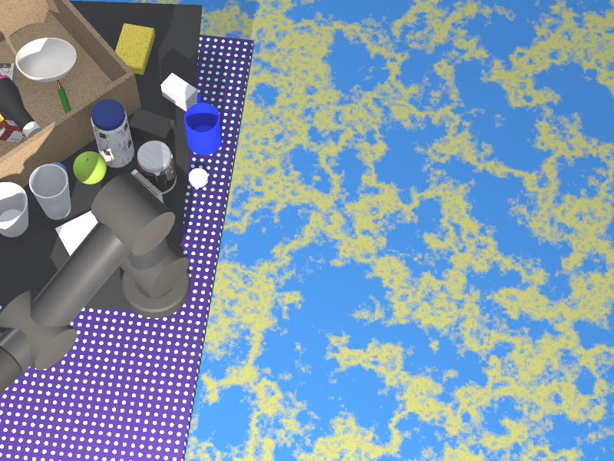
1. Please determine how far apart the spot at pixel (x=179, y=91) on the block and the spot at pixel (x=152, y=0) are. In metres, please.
1.01 metres.
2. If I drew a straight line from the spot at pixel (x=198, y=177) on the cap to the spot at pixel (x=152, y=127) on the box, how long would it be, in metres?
0.13 metres.
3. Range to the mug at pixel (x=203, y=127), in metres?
2.76 metres.
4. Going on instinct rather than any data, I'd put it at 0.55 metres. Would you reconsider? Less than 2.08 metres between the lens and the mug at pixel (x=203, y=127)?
No.
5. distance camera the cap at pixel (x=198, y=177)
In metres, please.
2.71 metres.
